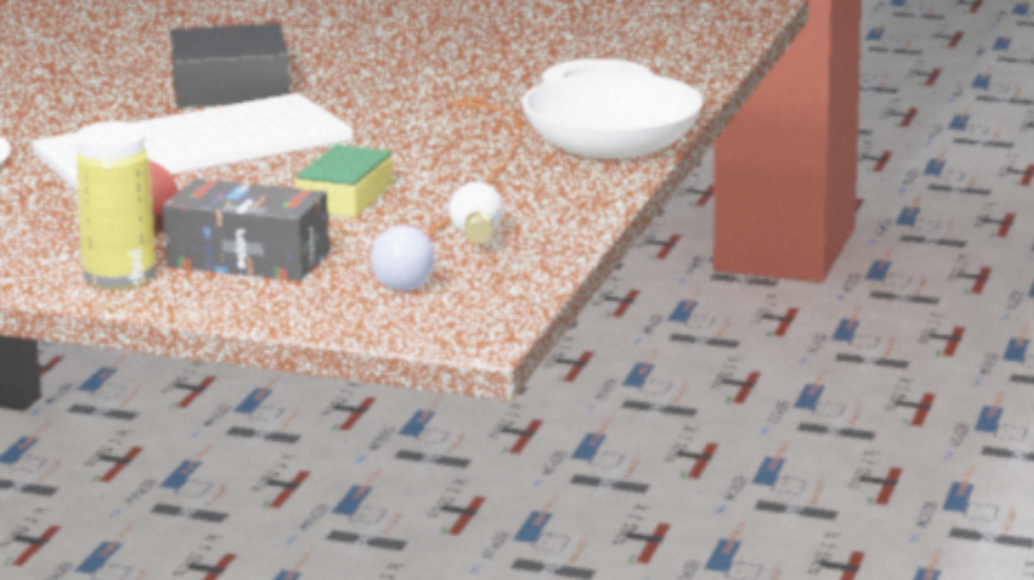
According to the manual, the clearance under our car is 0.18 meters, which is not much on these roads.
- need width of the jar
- 0.06 meters
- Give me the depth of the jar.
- 2.42 meters
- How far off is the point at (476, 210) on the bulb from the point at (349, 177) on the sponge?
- 0.15 meters
